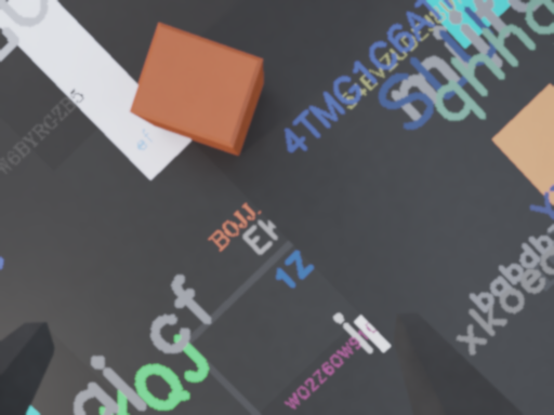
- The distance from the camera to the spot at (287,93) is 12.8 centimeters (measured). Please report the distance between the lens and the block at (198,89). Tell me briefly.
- The camera is 10.2 centimeters from the block at (198,89).
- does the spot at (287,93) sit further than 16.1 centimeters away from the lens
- Nope
